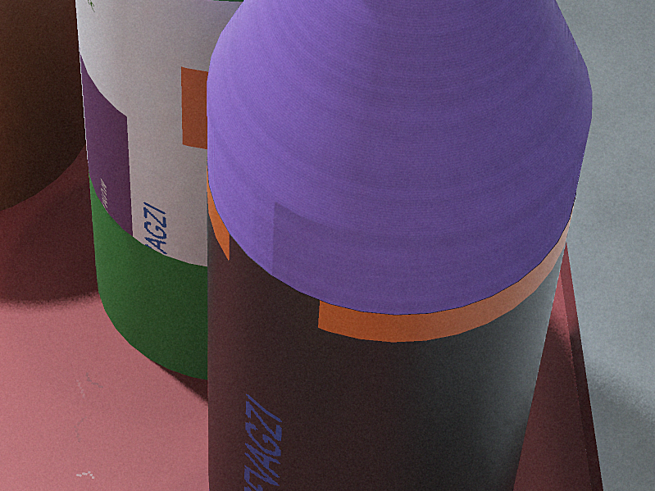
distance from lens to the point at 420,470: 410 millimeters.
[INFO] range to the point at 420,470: 410 millimeters
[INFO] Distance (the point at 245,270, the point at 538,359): 68 millimeters
